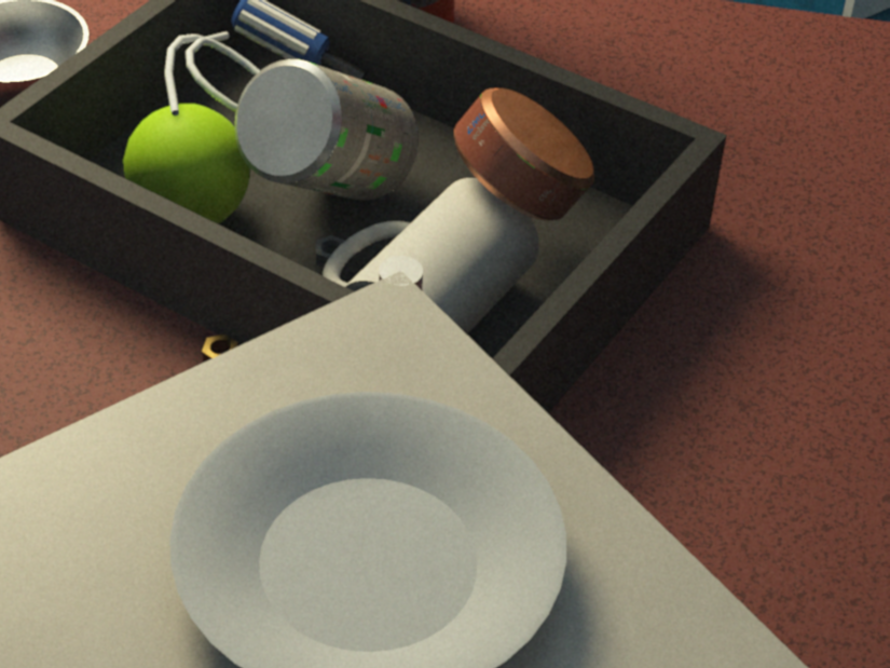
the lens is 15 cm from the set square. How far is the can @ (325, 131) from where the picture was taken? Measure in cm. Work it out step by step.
True span ~ 7.1 cm
Edges: (312, 189), (340, 74)
Span in the image = sqrt((340 - 312)**2 + (189 - 74)**2) = 118 px
Focal length ~ 1810 px
Distance from the camera = focal length * true span / span in the image = 1810 * 7.1 / 118 = 108.9 cm
